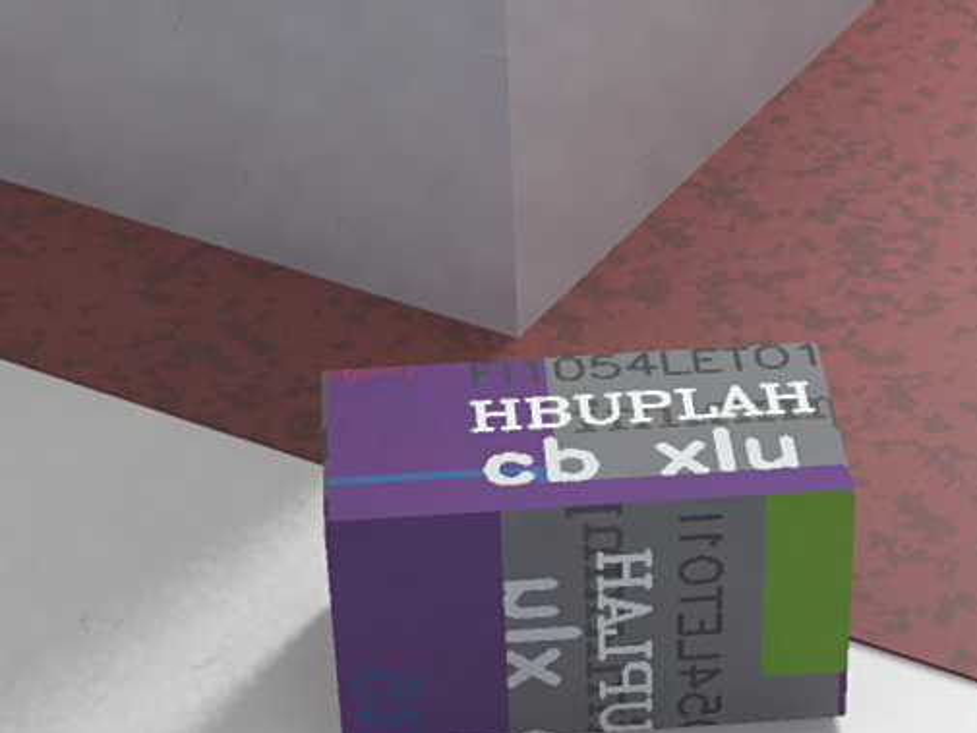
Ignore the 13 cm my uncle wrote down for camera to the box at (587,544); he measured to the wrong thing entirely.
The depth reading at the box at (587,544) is 44 cm.
